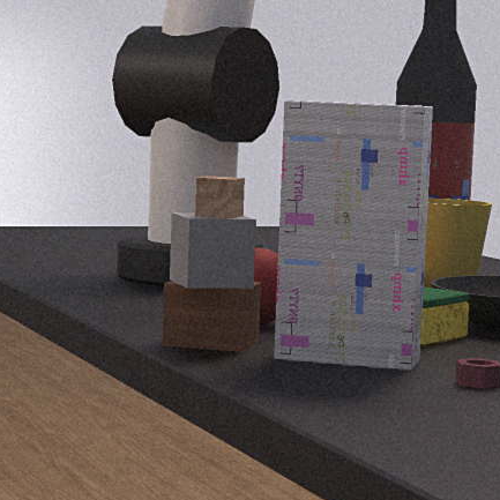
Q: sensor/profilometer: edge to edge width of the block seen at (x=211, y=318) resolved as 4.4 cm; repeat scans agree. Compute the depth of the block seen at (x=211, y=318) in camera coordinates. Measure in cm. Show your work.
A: Actual size = 4.4 cm (your figure)
Edge pixels: (211, 348), (212, 288)
Size in the image = sqrt((212 - 211)**2 + (348 - 288)**2) = 60 px
Focal length ~ 1520 px
Depth = focal length * actual size / size in the image = 1520 * 4.4 / 60 = 111.5 cm
